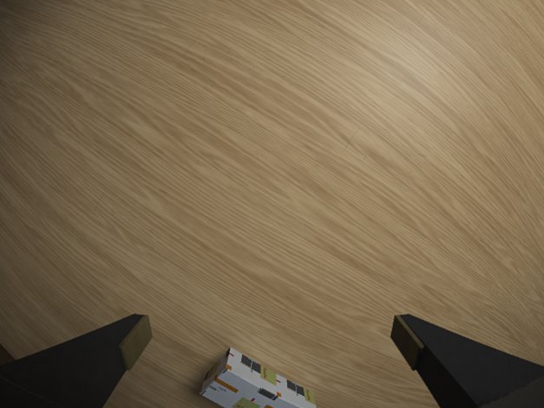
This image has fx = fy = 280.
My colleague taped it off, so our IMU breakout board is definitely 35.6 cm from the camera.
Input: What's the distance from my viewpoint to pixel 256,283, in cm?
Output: approximately 22.1 cm
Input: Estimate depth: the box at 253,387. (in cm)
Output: approximately 19.6 cm
